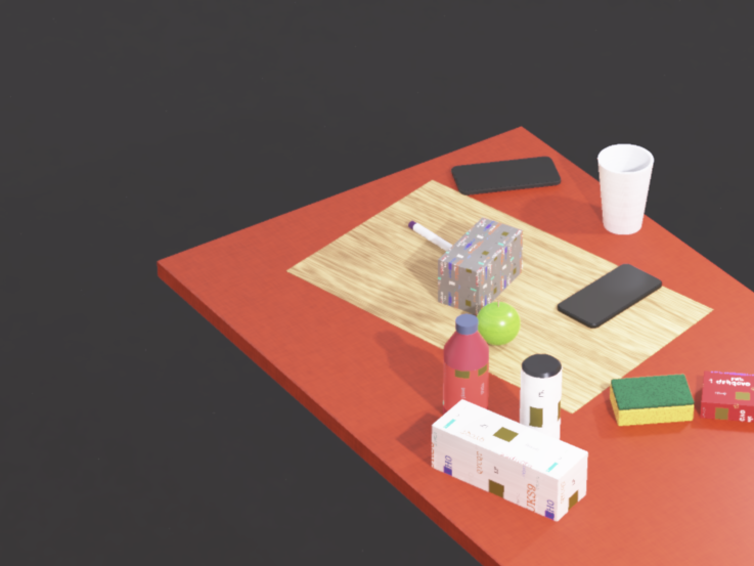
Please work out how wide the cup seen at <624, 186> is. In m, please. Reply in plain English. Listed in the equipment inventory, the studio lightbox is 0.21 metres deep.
0.07 metres or so.

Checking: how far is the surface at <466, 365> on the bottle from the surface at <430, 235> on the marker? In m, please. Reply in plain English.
I'd say 0.45 metres.

